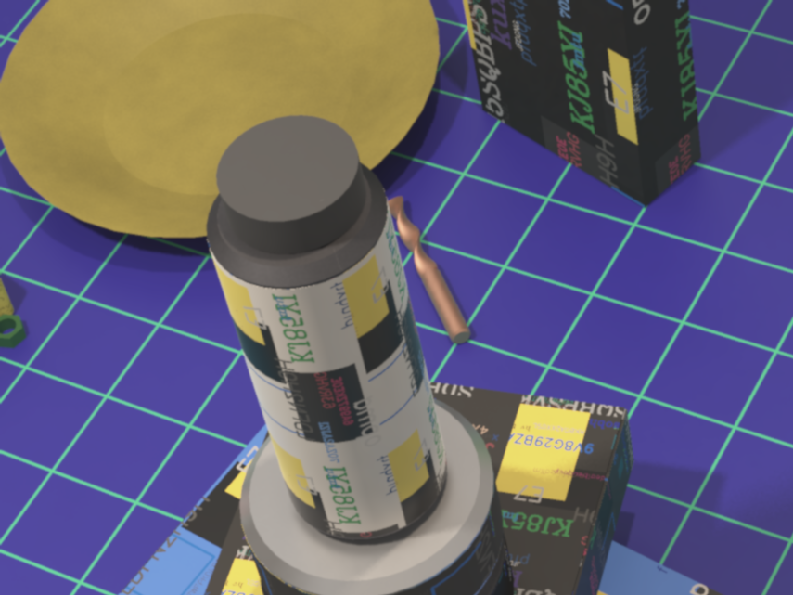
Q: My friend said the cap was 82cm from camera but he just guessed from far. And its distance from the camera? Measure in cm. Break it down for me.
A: Physical size: about 4.0 cm
Endpoints: (223, 204), (359, 165)
Size in the image = sqrt((359 - 223)^2 + (204 - 165)^2) = 141 px
Focal length: about 2450 px
Depth = focal length * physical size / size in the image = 2450 * 4.0 / 141 = 69.5 cm
